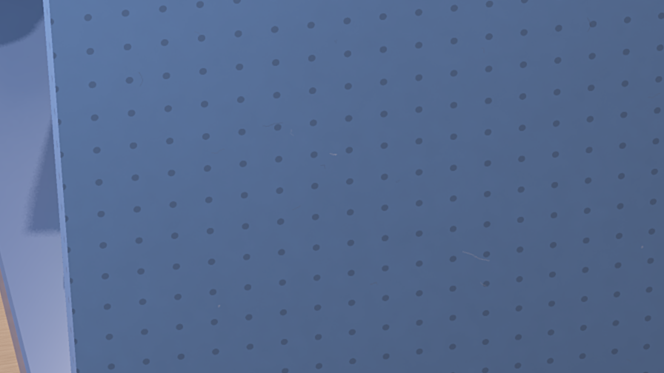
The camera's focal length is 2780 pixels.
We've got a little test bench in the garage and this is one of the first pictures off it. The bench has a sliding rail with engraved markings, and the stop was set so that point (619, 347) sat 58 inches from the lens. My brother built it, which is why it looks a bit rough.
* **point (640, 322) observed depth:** 57.8 inches
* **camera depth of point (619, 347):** 58 inches
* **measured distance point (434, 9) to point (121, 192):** 7 inches
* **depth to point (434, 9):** 53.1 inches
